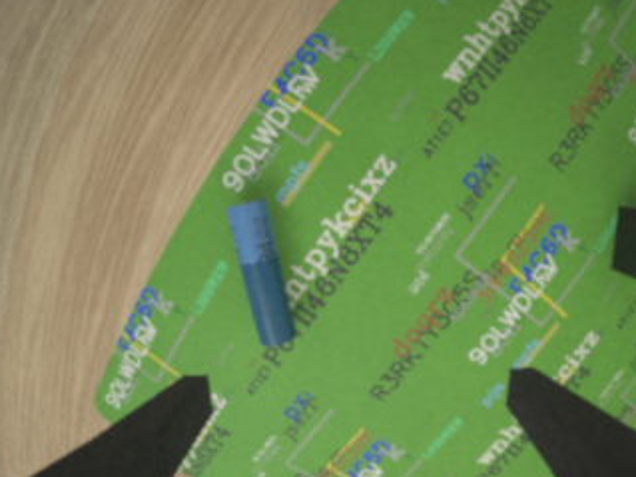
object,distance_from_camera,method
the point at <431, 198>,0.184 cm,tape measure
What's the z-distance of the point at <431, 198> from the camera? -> About 0.184 m, going by the photo. Is 0.184 cm a typo?
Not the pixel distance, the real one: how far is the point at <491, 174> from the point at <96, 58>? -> approx. 0.213 m
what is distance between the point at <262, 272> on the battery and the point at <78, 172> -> approx. 0.12 m
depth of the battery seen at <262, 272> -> approx. 0.176 m
